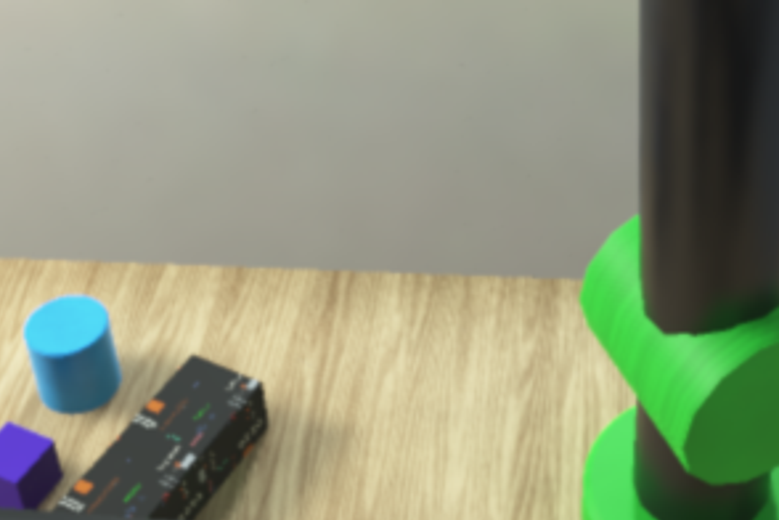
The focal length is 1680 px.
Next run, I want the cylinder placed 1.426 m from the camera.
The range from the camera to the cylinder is 0.877 m.
